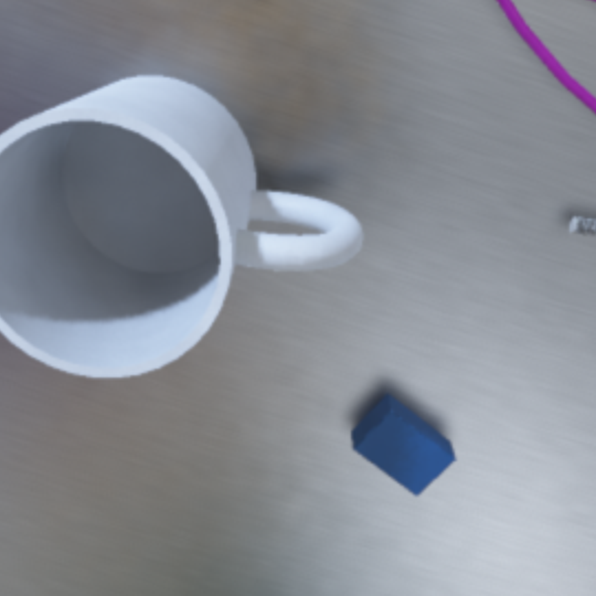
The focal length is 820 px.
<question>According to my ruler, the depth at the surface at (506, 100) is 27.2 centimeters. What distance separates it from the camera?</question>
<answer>Depth: 27.2 centimeters.</answer>
